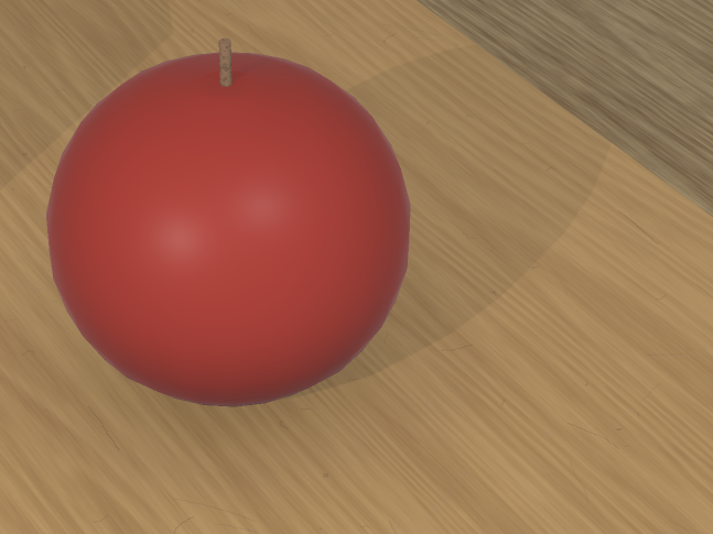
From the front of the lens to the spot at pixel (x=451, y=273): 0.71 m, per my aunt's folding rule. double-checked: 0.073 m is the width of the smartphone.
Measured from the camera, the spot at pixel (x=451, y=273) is 0.71 m away.
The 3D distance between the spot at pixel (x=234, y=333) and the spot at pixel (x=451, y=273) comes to 0.135 m.
